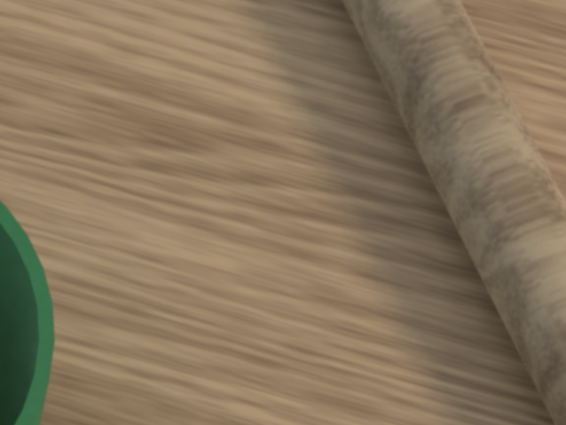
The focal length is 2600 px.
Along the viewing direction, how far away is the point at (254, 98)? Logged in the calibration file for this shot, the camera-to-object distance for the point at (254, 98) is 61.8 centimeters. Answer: It's 61.8 centimeters away.
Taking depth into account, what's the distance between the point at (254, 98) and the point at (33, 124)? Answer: I get 5.2 centimeters.
